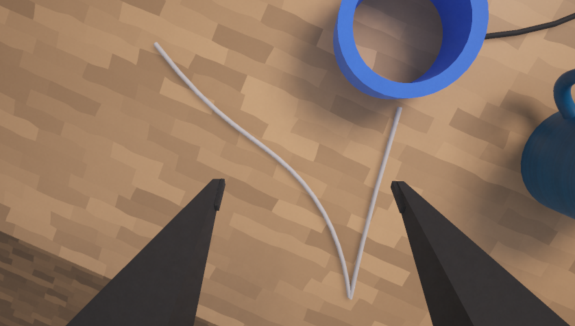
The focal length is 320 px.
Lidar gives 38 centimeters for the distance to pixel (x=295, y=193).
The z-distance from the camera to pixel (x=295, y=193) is 38 centimeters.
